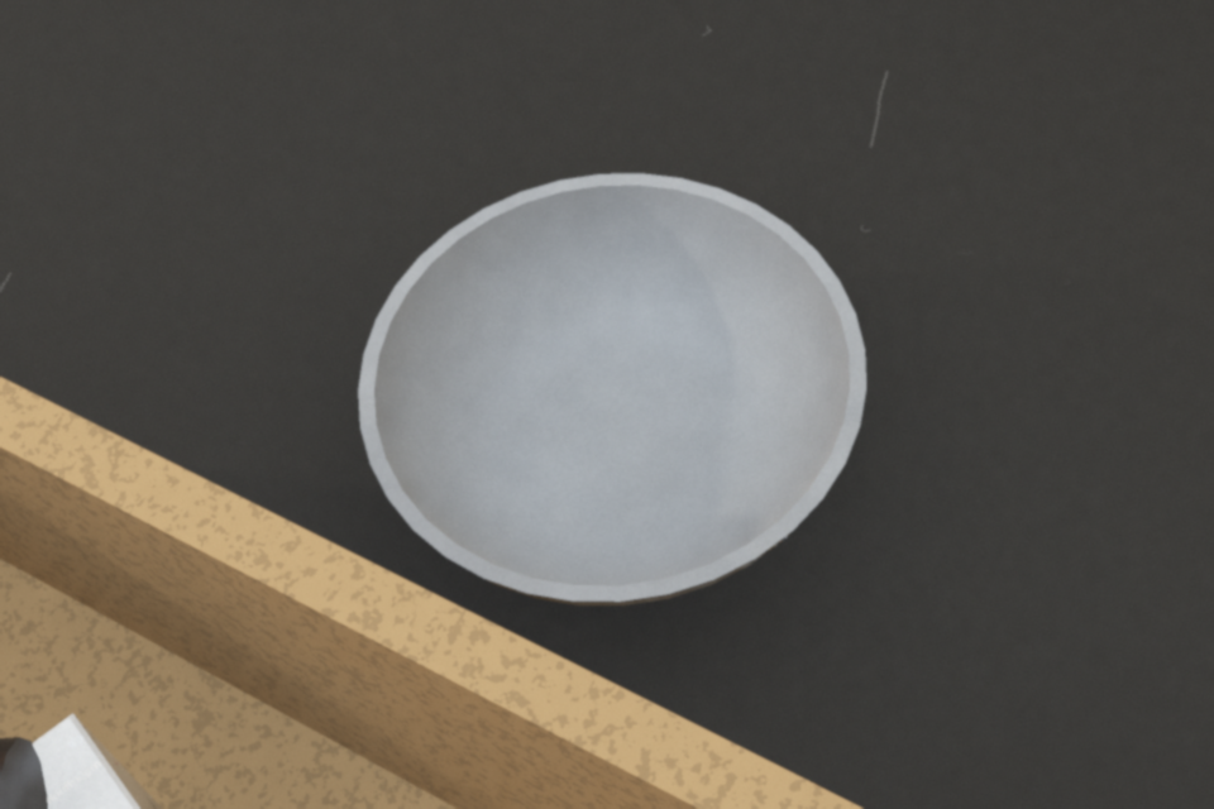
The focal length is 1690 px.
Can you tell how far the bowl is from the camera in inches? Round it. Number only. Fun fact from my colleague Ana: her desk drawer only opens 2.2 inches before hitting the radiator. 13
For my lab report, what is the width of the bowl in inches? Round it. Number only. 4
